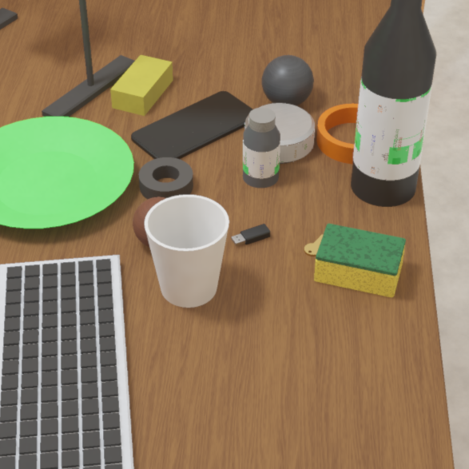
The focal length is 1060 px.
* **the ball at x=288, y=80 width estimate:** 2.6 inches
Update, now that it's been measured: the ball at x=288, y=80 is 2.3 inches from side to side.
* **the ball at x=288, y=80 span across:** 2.3 inches
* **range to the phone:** 46.8 inches
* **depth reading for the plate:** 44.8 inches
